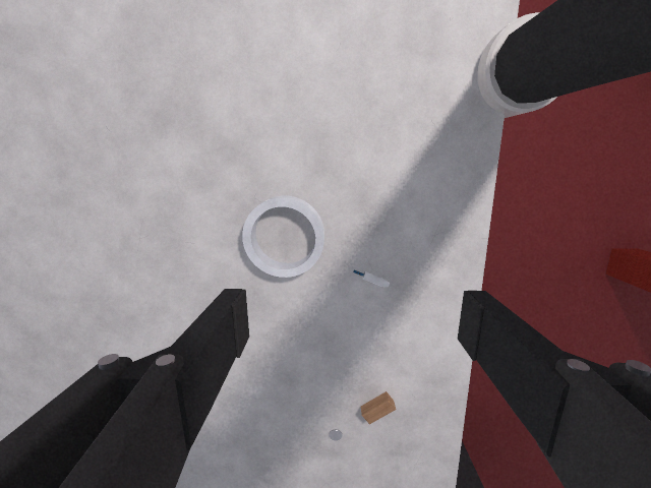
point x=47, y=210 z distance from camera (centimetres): 37
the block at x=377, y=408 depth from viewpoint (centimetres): 41.7
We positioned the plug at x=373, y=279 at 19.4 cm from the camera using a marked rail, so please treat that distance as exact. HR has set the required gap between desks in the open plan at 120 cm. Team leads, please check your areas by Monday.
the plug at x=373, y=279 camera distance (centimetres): 19.4
